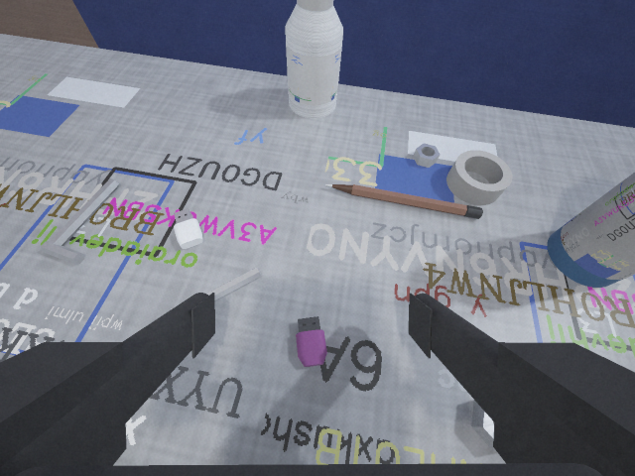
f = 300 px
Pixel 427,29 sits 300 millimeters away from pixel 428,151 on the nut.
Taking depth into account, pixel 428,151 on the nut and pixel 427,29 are 300 millimeters apart.
